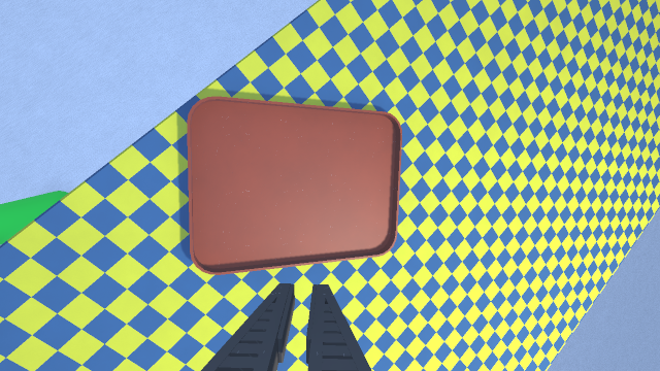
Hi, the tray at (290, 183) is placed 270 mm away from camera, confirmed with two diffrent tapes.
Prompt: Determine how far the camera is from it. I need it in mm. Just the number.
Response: 270

